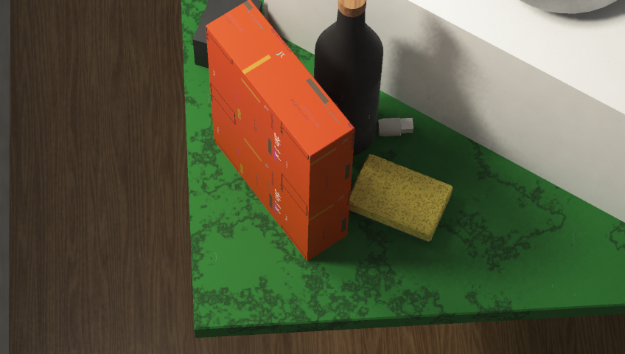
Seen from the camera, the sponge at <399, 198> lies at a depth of 220cm.
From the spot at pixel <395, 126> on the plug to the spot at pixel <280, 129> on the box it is 29cm.
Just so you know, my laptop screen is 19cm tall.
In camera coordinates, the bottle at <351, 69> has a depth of 208cm.
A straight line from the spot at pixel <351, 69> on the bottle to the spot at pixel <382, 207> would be 20cm long.
